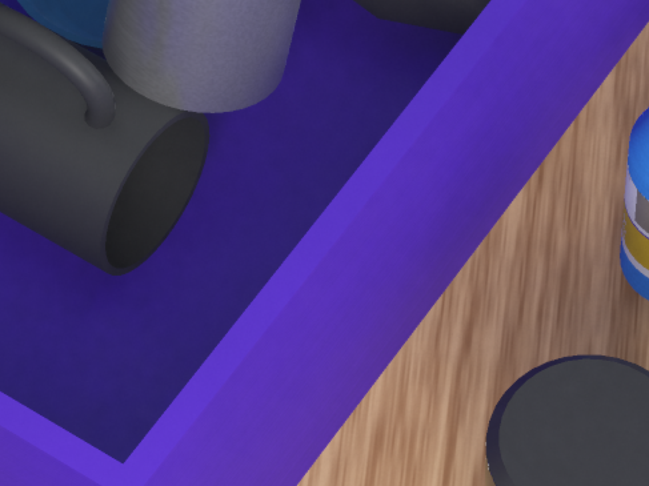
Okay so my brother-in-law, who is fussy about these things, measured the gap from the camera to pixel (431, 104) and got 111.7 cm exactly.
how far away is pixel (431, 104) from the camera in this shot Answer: 111.7 cm, as you mentioned.
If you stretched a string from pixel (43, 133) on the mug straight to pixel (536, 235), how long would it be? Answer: 18.7 cm
